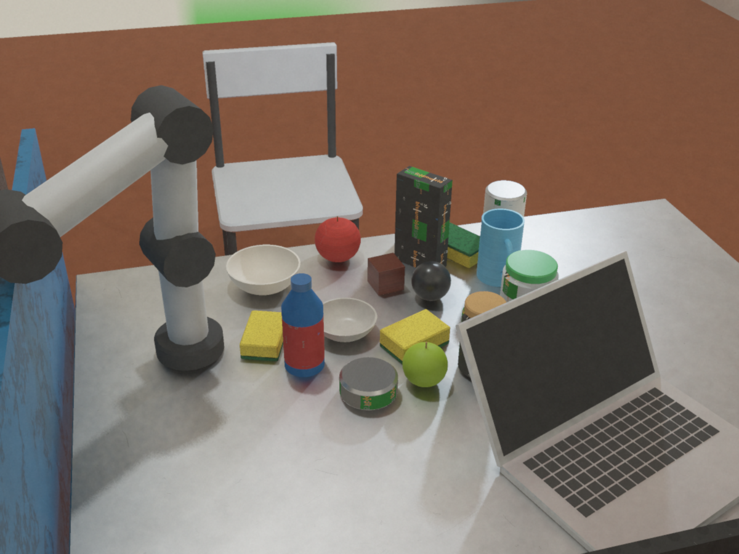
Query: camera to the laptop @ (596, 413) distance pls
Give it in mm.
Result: roughly 1214 mm
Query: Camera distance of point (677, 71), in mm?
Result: roughly 4980 mm
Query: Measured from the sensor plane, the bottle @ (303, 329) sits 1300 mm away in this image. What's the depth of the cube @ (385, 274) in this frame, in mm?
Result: roughly 1519 mm
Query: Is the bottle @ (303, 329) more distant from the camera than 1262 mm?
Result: yes
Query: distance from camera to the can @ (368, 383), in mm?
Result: roughly 1284 mm
